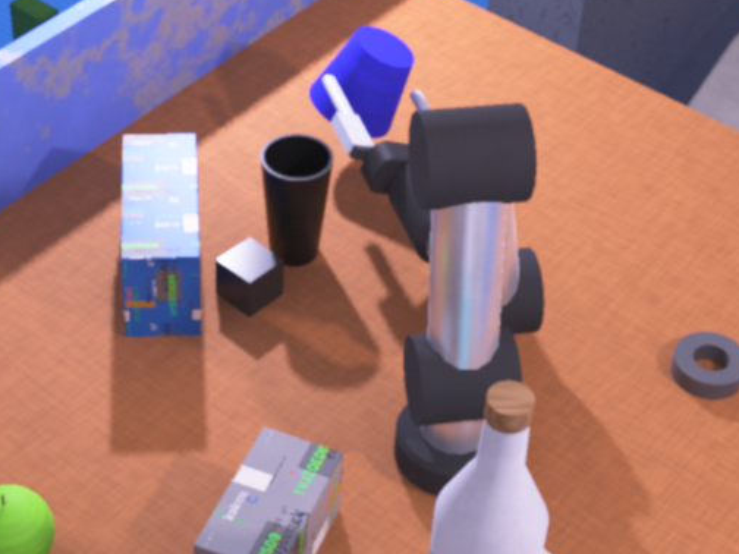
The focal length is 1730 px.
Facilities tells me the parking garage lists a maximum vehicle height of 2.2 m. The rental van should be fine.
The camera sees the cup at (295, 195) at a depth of 1.5 m.
